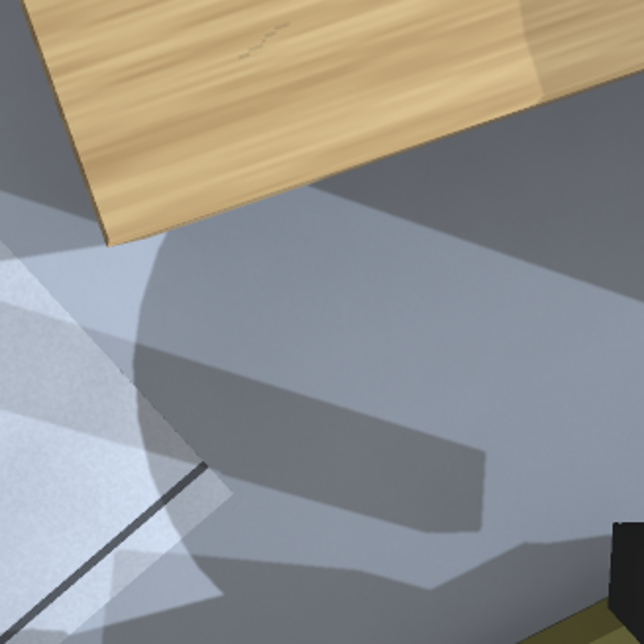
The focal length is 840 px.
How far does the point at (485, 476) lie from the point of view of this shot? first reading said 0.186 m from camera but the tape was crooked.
0.136 m
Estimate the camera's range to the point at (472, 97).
0.084 m
